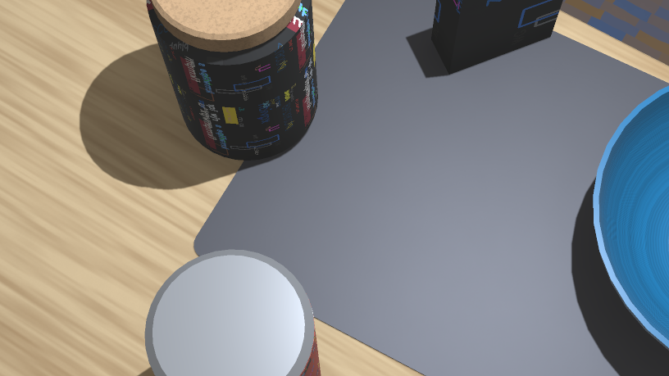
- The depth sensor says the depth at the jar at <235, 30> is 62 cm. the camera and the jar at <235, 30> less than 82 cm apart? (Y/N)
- Y
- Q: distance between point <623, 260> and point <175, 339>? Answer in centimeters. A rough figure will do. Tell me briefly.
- Straight line: 31 cm.
